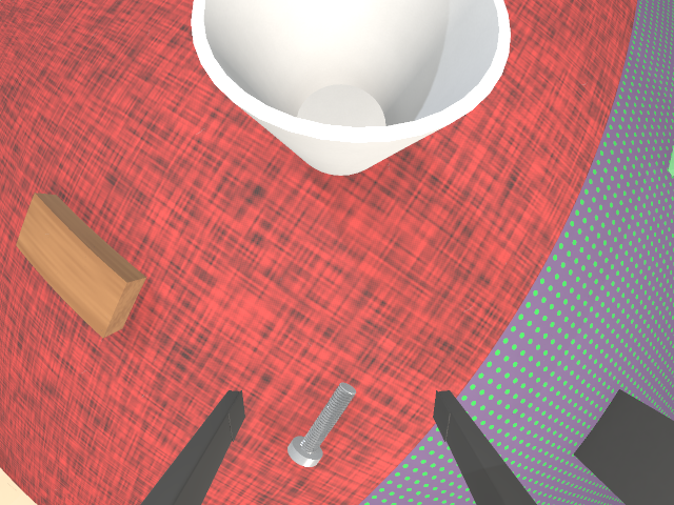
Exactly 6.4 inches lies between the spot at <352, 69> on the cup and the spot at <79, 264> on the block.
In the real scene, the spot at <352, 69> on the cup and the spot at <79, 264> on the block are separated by 6.4 inches, point to point.
